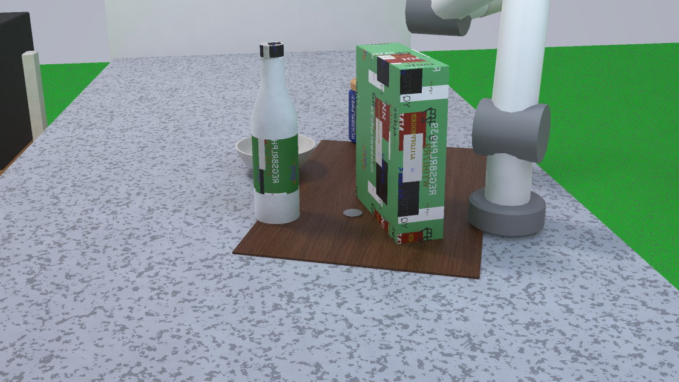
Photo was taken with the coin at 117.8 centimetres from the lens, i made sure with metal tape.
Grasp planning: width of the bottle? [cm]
6.9 centimetres wide.

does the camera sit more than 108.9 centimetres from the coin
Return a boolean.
true

